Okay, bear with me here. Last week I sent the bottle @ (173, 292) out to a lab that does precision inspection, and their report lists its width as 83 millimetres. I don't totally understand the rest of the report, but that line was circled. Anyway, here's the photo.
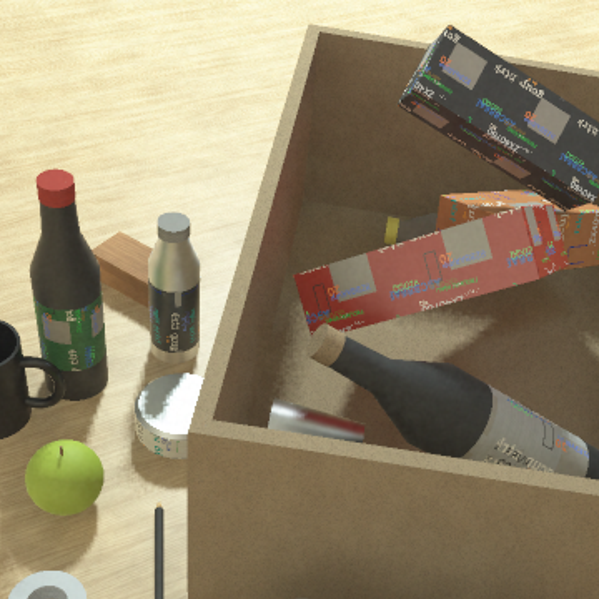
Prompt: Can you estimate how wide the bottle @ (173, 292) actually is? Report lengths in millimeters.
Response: 83 millimetres

